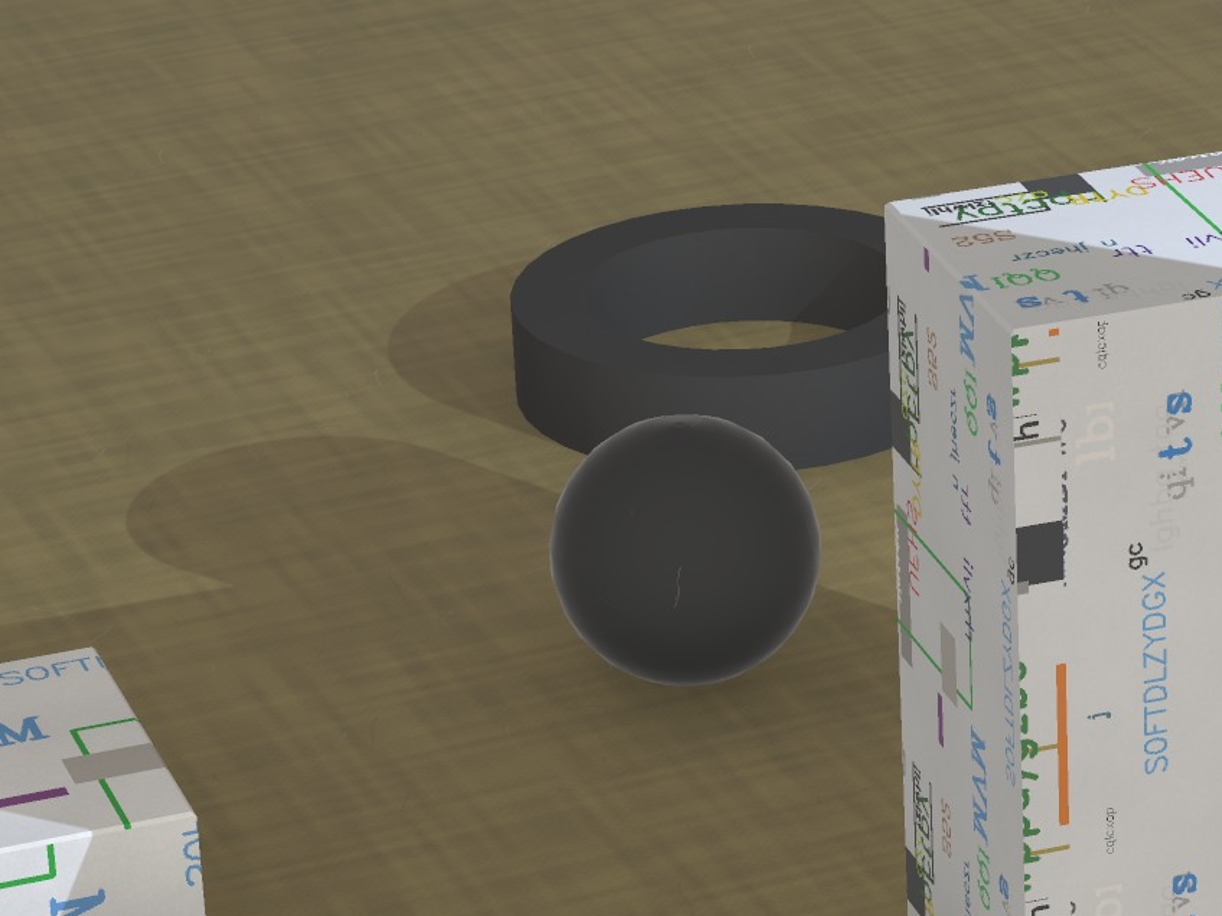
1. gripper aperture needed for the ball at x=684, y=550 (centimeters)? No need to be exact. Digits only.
6
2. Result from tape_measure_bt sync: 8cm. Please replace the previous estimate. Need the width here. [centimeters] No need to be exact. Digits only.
8
